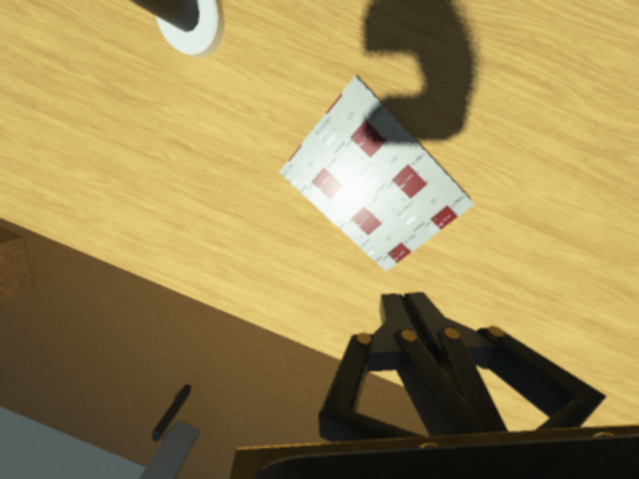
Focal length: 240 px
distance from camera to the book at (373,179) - 35.7 cm
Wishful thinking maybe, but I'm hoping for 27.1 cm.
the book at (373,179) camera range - 35.7 cm
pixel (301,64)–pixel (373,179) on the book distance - 18.7 cm
